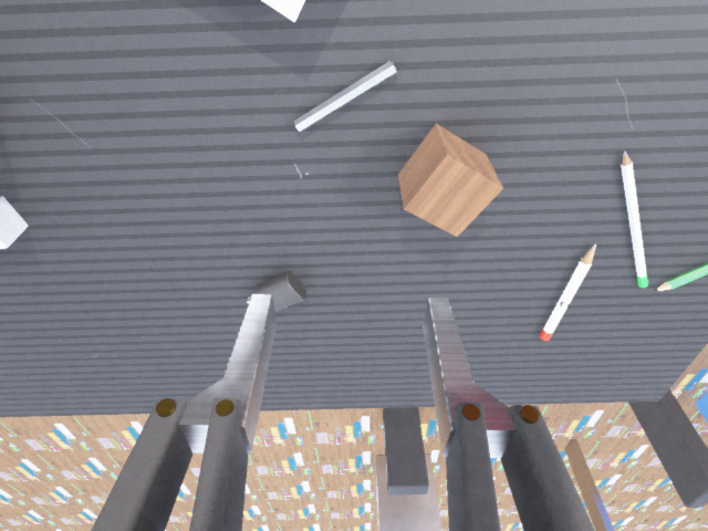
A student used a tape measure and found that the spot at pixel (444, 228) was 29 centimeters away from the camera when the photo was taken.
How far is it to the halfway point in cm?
14.5 centimetres
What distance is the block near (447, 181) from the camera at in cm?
26.6 centimetres
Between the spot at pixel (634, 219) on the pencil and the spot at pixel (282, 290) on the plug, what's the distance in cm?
29 centimetres
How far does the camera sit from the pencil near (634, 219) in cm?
33.4 centimetres
